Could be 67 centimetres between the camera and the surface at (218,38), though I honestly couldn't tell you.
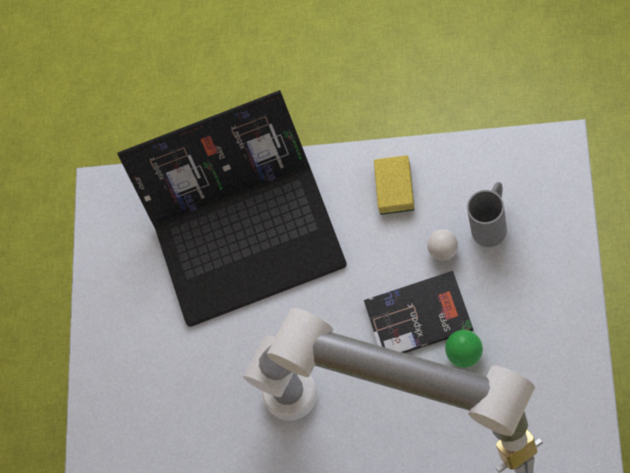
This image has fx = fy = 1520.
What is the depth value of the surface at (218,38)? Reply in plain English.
The camera depth at the surface at (218,38) is 384 centimetres.

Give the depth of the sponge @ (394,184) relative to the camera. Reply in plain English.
Measured from the camera, the sponge @ (394,184) is 283 centimetres away.

